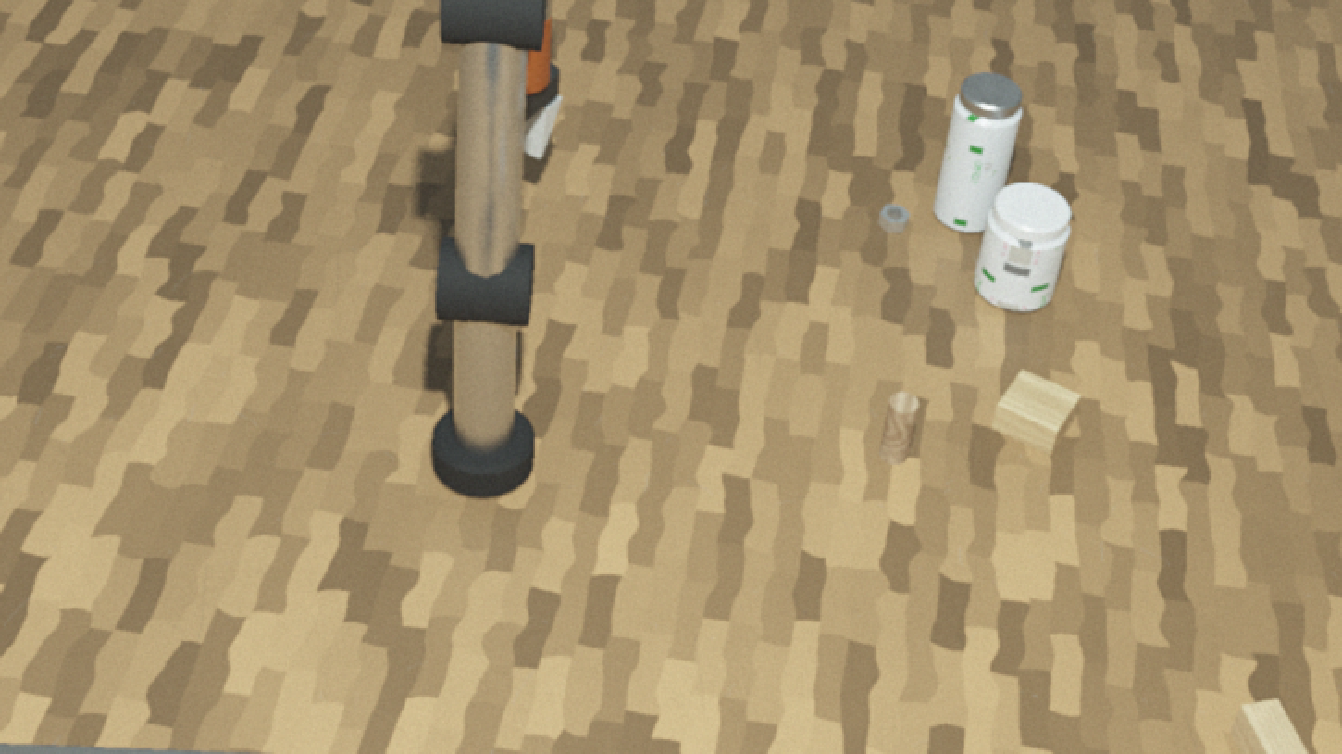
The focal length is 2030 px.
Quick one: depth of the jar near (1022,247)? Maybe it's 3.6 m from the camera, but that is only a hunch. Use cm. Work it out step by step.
Actual size ≈ 7.3 cm
Opposite edges: (983, 237), (1062, 256)
Apparent size = √((1062 − 983)² + (256 − 237)²) = 81 px
Distance from the camera = focal length × actual size ÷ apparent size = 2030 × 7.3 ÷ 81 = 183.0 cm
